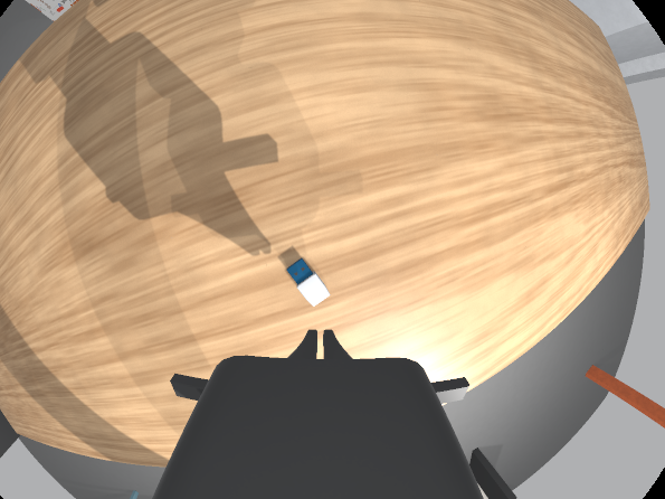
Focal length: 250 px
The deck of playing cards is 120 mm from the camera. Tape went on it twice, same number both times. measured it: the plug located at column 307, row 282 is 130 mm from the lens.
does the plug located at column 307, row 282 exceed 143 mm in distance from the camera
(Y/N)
N

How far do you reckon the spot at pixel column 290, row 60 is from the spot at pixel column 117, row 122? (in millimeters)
about 118 mm

